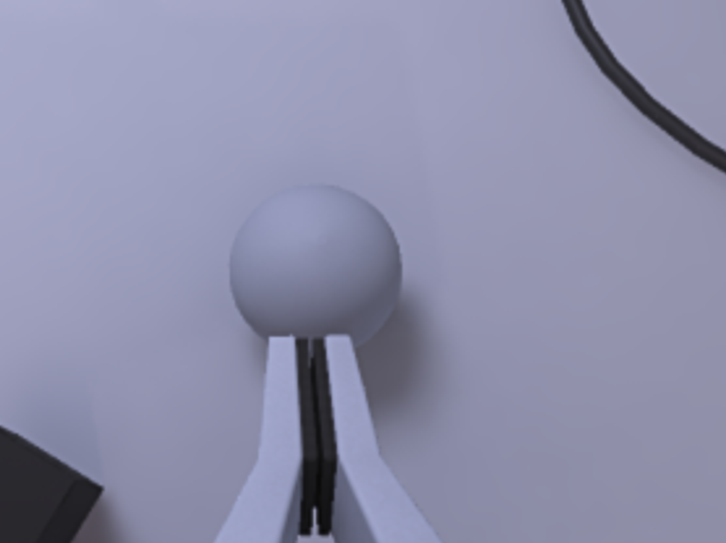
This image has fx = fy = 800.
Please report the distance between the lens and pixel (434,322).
0.223 metres

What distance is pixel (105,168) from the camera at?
0.224 metres

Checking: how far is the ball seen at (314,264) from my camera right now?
0.178 metres

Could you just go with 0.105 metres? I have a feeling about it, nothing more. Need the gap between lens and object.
0.178 metres

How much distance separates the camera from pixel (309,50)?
0.245 metres

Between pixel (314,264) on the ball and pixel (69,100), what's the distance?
0.104 metres

